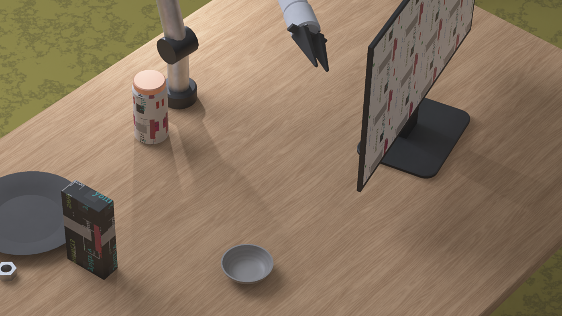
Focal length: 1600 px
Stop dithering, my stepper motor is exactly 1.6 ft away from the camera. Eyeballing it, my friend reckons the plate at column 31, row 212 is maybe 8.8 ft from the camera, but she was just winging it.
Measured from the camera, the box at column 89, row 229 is 9.3 ft away.
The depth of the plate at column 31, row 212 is 9.9 ft.
